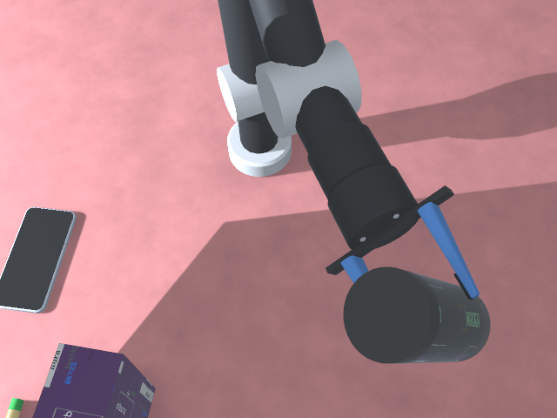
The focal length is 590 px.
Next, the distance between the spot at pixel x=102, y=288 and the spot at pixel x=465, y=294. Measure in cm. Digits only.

52.1

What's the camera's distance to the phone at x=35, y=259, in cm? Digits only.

80.4

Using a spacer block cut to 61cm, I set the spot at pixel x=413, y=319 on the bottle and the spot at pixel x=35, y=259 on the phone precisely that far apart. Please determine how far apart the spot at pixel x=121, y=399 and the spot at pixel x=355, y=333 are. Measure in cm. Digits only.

32.3

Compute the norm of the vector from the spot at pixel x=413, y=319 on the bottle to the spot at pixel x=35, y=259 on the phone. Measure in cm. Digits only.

61

